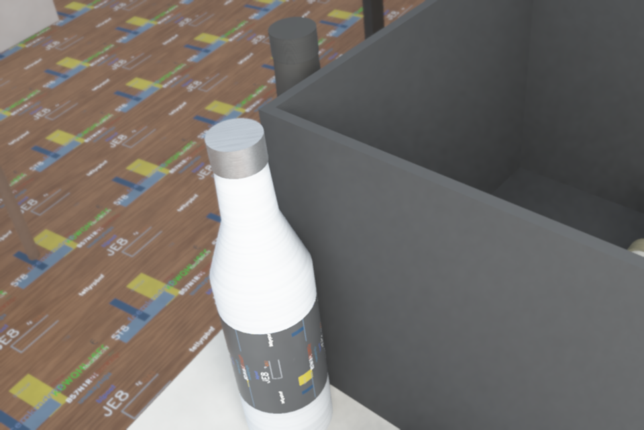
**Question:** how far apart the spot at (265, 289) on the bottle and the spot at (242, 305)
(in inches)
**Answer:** ~0.6 inches.

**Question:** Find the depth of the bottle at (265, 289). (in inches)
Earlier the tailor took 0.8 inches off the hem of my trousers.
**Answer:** ~16.8 inches.

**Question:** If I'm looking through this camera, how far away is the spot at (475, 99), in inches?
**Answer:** ~23.9 inches.

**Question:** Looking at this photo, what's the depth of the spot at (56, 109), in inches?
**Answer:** ~94.5 inches.

